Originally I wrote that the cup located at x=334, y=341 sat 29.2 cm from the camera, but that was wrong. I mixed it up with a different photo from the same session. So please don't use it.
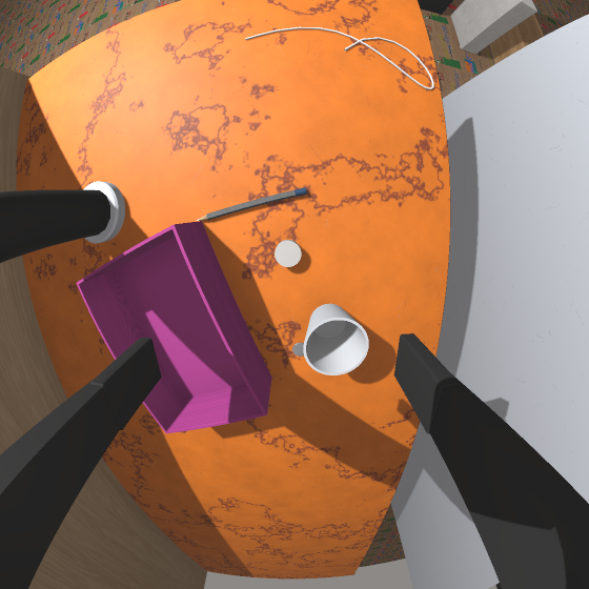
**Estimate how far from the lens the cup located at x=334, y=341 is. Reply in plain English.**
The depth of the cup located at x=334, y=341 is 35.4 cm.

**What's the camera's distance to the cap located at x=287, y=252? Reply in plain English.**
The scene depth at the cap located at x=287, y=252 is 31.8 cm.

